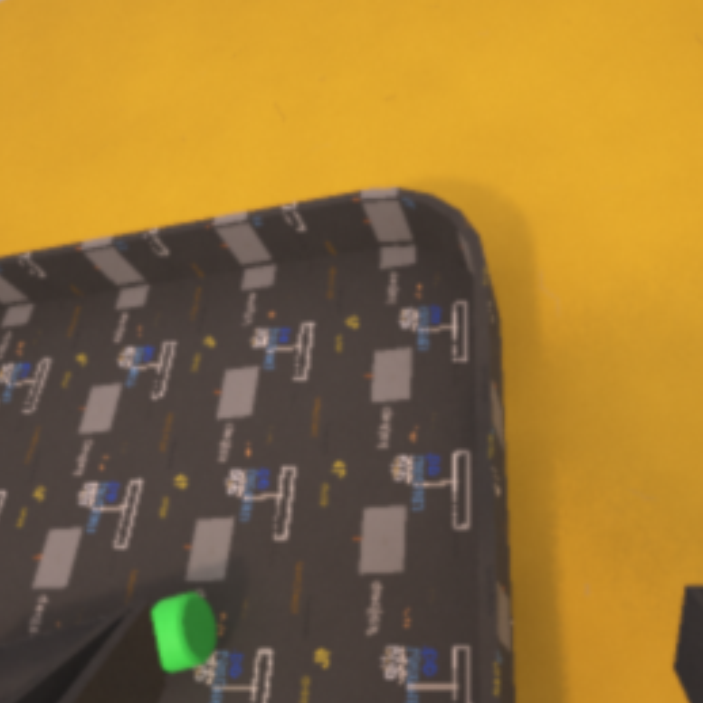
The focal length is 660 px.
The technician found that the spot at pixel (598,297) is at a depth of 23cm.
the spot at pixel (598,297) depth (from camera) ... 23cm
